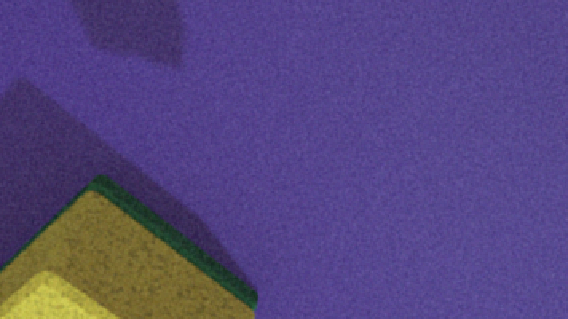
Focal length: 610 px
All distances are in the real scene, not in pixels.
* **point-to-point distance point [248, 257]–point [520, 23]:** 88 mm
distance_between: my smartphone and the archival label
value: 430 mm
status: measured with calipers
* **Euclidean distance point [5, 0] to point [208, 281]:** 84 mm
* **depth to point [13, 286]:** 140 mm
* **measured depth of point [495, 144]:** 137 mm
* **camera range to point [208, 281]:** 161 mm
